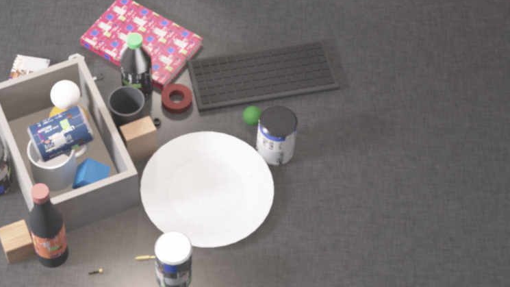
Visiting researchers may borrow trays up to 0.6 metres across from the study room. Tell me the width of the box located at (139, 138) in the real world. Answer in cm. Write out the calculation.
Depth ≈ 207.8 cm
Edge pixels: (125, 145), (156, 133)
Apparent size = sqrt((156 - 125)^2 + (145 - 133)^2) = 33 px
Focal length ≈ 1070 px
Physical size = depth * apparent size / focal length = 207.8 * 33 / 1070 = 6.4 cm
